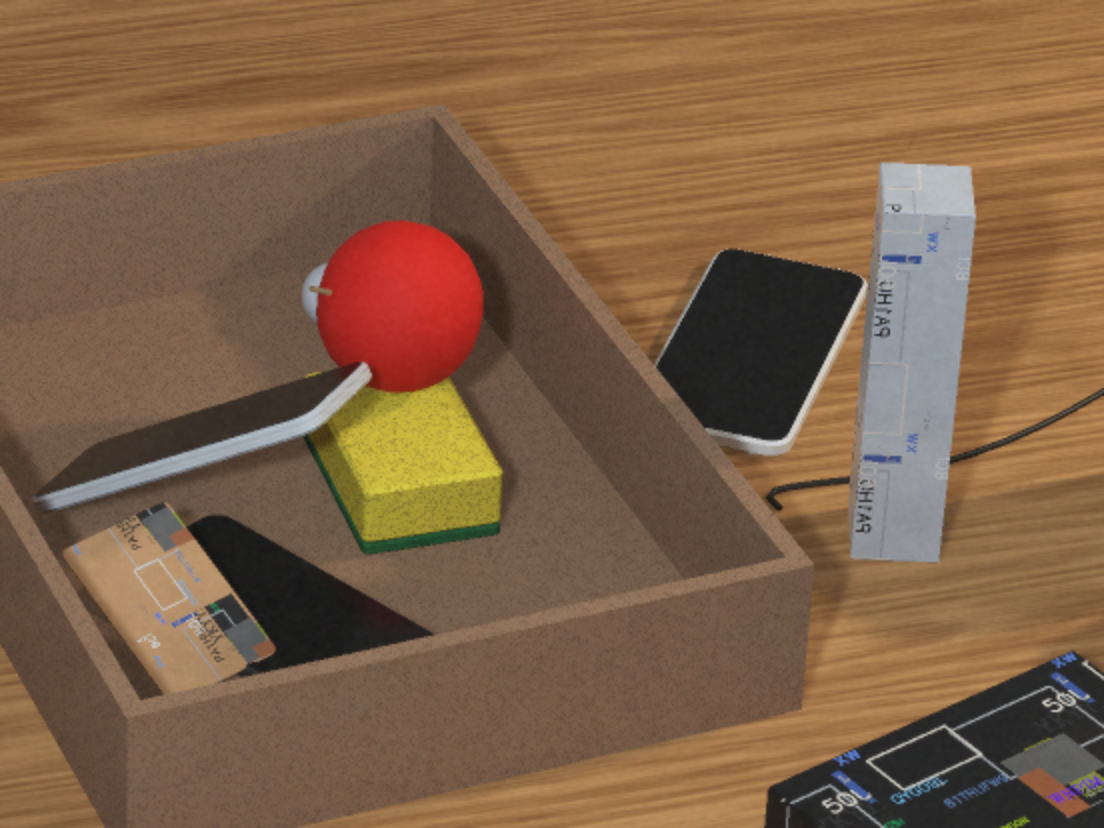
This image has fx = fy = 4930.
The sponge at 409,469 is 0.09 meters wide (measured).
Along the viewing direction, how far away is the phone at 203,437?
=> 2.71 meters
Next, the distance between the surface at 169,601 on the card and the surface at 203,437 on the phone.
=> 0.11 meters
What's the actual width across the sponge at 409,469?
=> 0.09 meters
